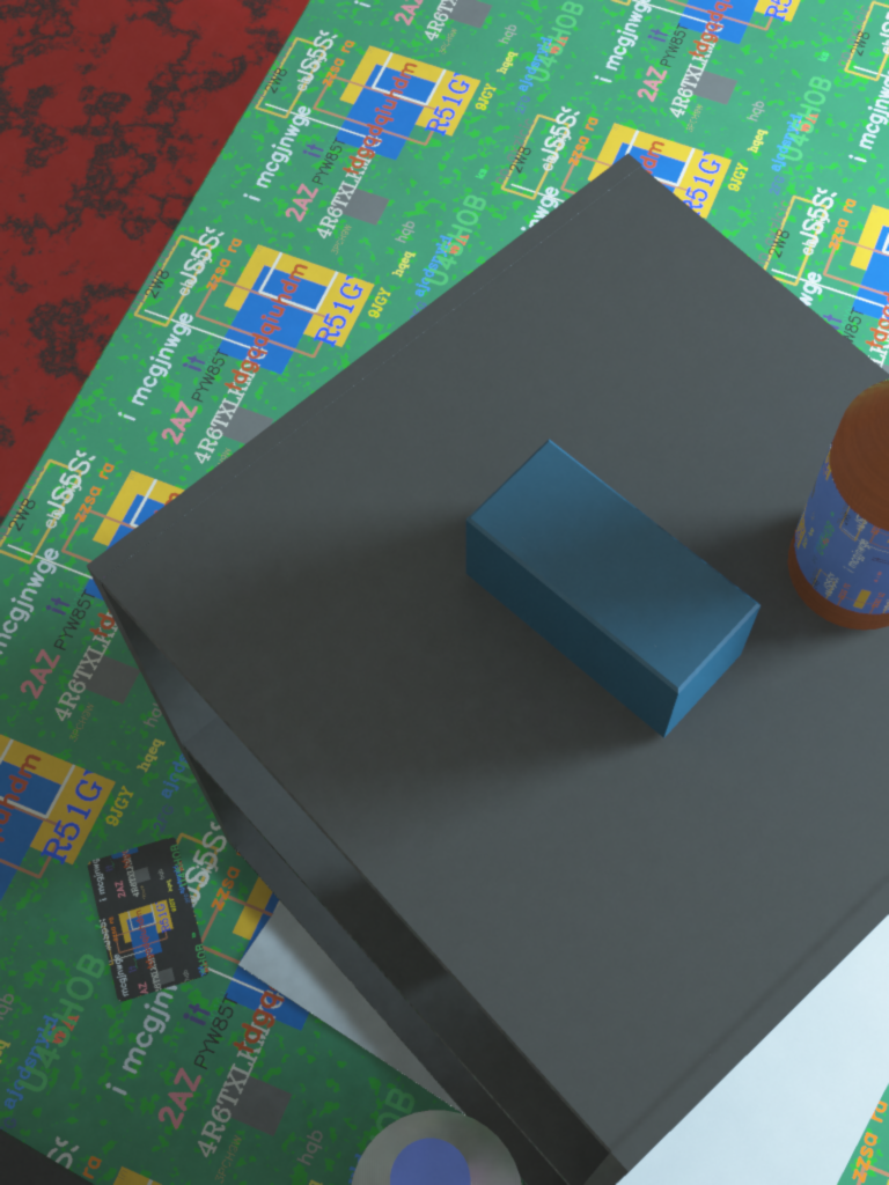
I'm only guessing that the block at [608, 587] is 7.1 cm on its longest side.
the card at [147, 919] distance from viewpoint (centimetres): 94.8
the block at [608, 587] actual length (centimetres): 10.3
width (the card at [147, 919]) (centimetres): 5.3
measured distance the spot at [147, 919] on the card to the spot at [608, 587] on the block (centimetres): 49.7
